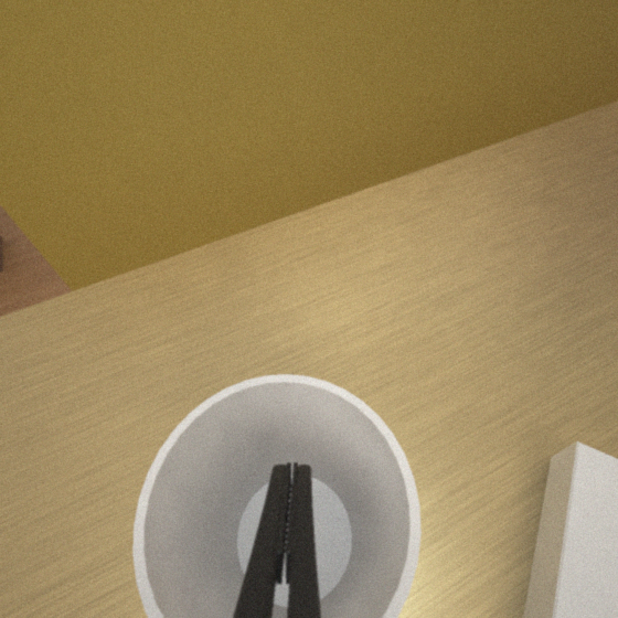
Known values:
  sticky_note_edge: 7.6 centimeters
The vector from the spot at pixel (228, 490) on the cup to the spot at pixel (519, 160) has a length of 37 centimeters.
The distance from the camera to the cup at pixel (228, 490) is 16.8 centimeters.
